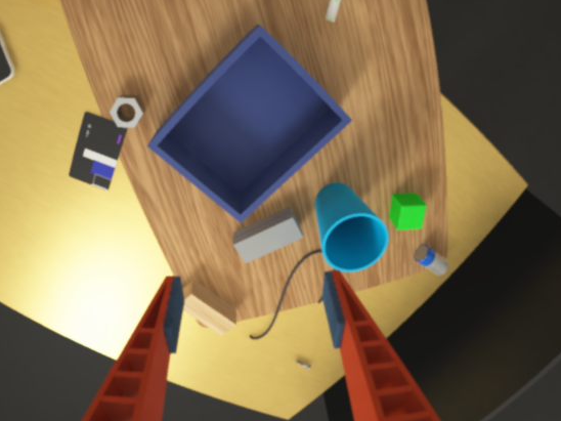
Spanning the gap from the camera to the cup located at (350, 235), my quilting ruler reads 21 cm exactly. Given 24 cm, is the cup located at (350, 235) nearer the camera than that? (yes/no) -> Yes.
